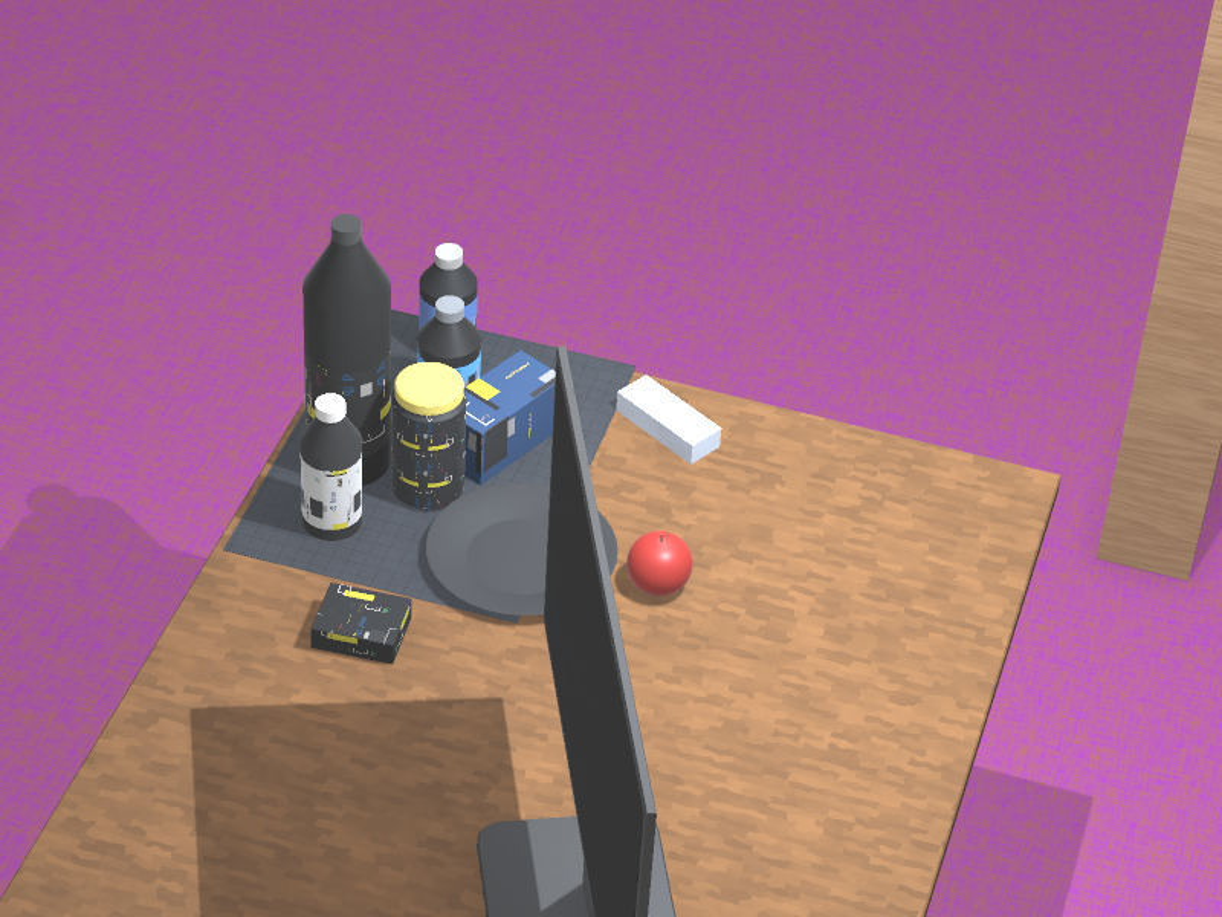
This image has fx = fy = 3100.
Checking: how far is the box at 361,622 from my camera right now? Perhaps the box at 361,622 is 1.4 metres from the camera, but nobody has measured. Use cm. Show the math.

Actual size ≈ 8.8 cm
Opposite edges: (318, 614), (405, 632)
Size in the image = √((405 − 318)² + (632 − 614)²) = 89 px
Distance from the camera = focal length × actual size ÷ size in the image = 3100 × 8.8 ÷ 89 = 306.5 cm
